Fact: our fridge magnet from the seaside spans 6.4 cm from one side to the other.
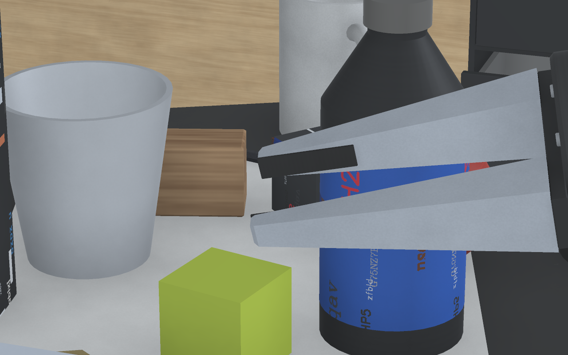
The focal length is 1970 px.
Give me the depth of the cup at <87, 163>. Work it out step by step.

Real size ≈ 7.3 cm
Opposite edges: (10, 174), (162, 165)
Apparent size = √((162 - 10)² + (174 - 165)²) = 152 px
Distance = focal length × real size / apparent size = 1970 × 7.3 / 152 = 94.6 cm
